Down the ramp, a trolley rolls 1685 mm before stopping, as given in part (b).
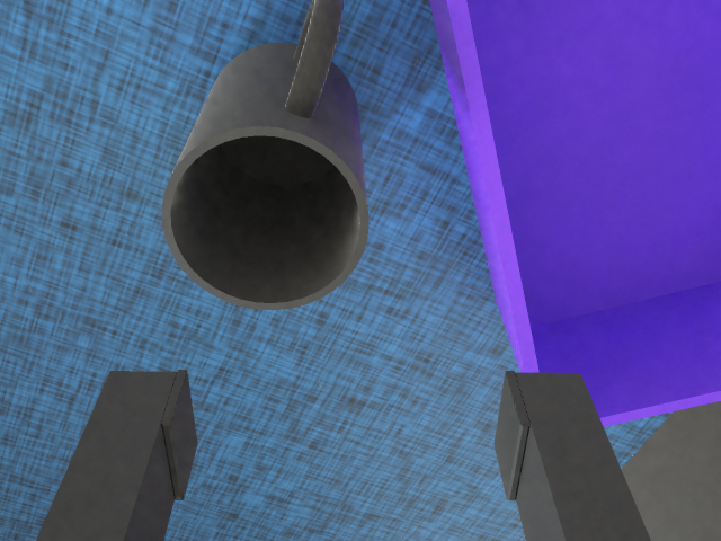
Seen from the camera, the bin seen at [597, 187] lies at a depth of 349 mm.
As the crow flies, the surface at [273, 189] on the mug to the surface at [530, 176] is 123 mm.
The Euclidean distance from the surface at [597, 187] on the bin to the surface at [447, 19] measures 143 mm.
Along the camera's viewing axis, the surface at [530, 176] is 345 mm out.
